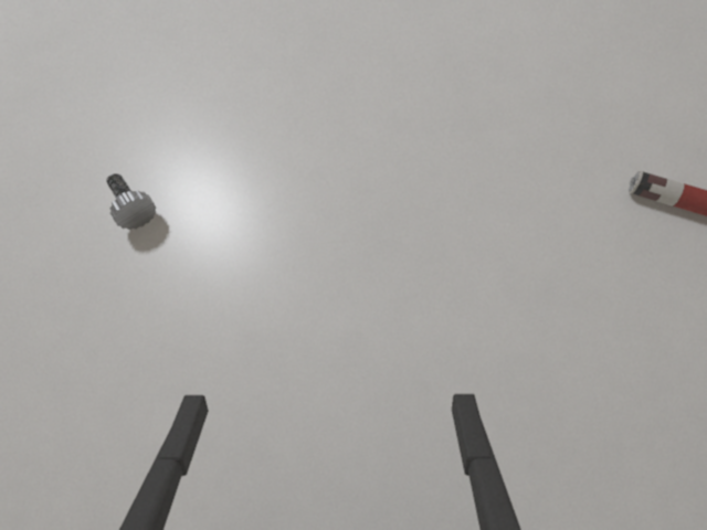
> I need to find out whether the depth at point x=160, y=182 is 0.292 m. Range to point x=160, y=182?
It's about 0.243 m away.
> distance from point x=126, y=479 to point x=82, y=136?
0.18 m
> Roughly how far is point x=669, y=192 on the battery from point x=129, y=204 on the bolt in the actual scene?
That's roughly 0.236 m.
